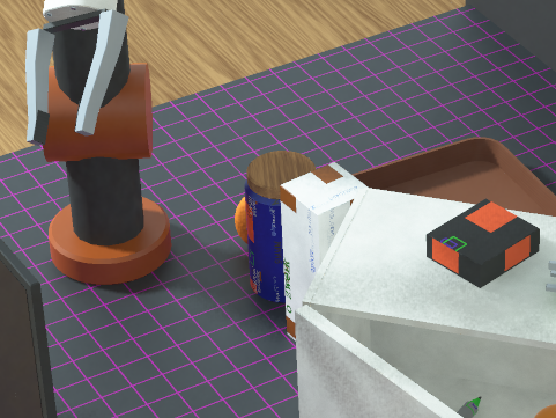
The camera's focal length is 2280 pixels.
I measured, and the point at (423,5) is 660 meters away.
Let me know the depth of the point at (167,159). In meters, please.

Approx. 2.67 meters.

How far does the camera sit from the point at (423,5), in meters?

660 meters can't be right. It looks like about 4.76 meters.

